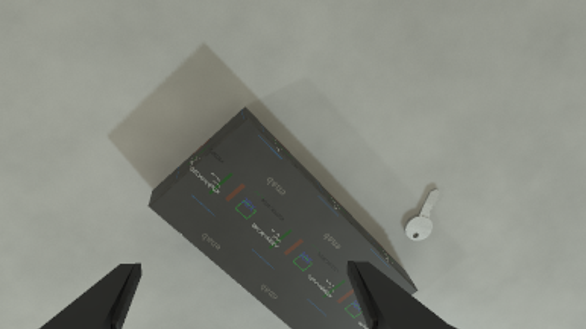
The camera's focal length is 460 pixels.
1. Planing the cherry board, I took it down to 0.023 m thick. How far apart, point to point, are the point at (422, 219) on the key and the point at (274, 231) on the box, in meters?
0.105 m
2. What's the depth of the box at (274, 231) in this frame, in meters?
0.282 m
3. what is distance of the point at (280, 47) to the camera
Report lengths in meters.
0.259 m
